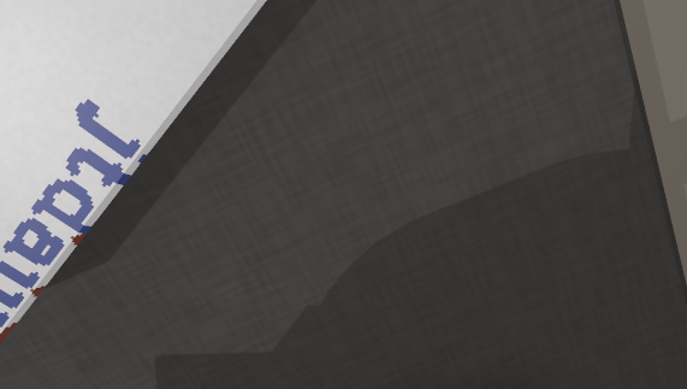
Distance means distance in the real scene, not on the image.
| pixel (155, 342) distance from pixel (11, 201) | 7.8 centimetres |
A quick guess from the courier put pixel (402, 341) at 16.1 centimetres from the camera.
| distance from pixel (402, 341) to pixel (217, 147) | 6 centimetres |
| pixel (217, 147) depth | 12.6 centimetres |
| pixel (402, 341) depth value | 14.7 centimetres |
